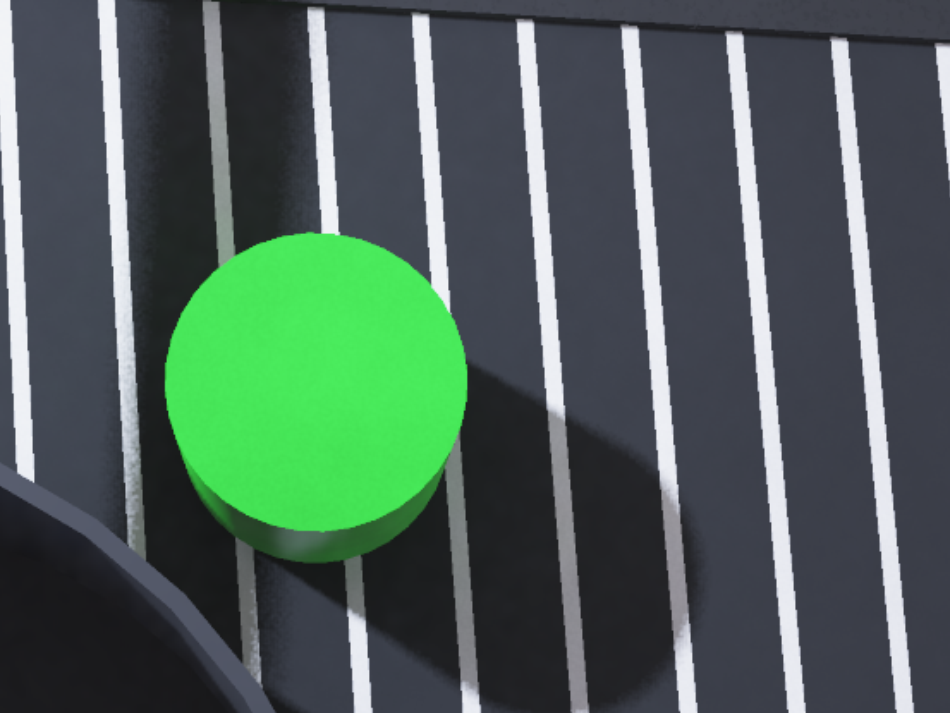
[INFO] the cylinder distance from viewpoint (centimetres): 46
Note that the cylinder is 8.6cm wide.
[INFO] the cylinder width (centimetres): 8.6
